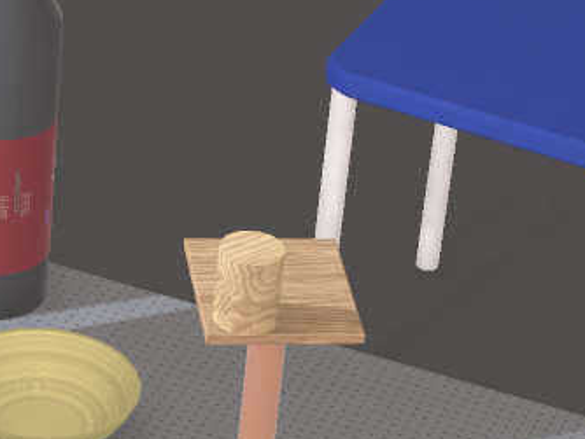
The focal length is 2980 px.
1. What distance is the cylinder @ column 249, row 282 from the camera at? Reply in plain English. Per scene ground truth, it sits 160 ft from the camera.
It looks closer to 6.1 ft, so I'd double-check that 160 ft.
